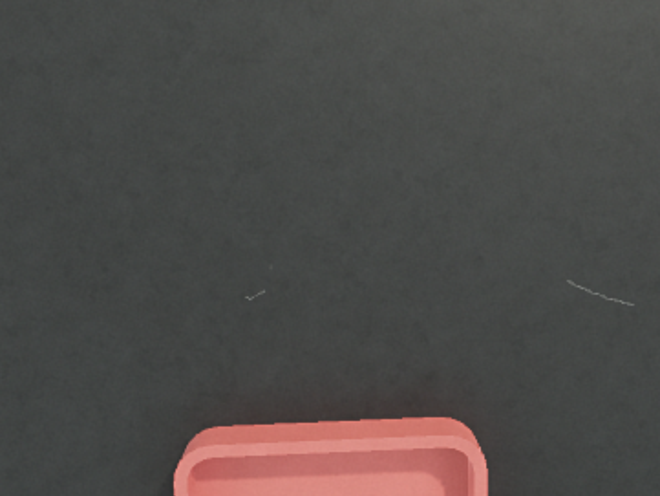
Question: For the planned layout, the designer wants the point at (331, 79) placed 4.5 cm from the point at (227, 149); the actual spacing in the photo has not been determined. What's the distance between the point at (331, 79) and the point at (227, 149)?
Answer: 3.6 cm

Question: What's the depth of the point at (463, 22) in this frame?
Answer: 20.3 cm

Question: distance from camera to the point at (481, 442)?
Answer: 22.3 cm

